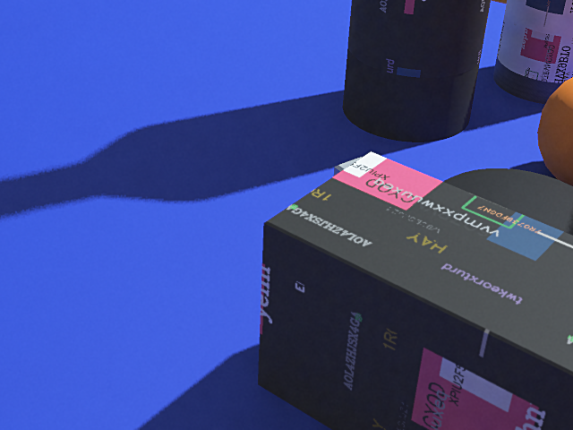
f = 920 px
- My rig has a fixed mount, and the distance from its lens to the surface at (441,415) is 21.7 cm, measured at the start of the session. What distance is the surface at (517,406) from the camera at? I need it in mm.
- 201 mm
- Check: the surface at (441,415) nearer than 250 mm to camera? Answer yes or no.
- Yes
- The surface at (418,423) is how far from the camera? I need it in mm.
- 223 mm
